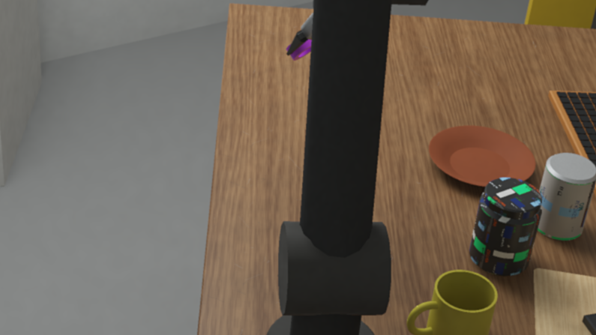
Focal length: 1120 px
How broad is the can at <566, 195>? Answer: 0.07 m
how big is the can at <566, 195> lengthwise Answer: 0.13 m
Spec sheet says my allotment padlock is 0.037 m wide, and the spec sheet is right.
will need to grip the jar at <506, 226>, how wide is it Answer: 0.08 m
